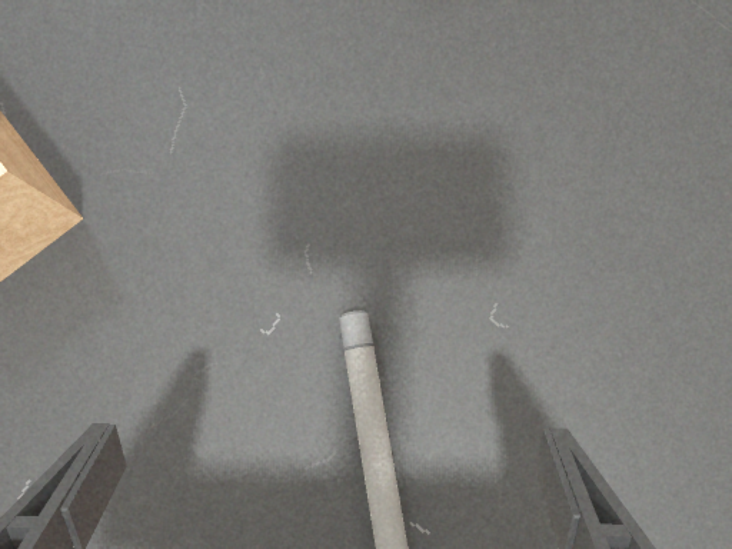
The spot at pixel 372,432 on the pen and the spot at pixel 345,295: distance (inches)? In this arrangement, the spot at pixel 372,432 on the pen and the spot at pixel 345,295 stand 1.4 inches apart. 1.4
